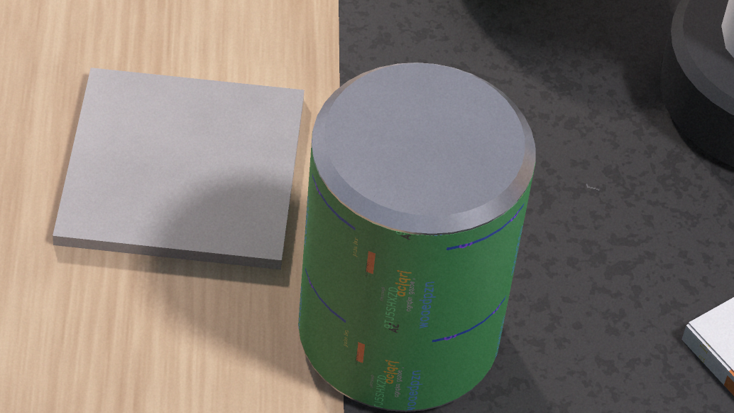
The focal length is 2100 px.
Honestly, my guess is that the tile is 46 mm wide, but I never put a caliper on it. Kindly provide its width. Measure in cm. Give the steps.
Distance ≈ 81.3 cm
Edges: (71, 155), (292, 179)
Apparent size = √((292 - 71)² + (179 - 155)²) = 222 px
True size = distance · apparent size / focal length = 81.3 · 222 / 2100 = 8.6 cm
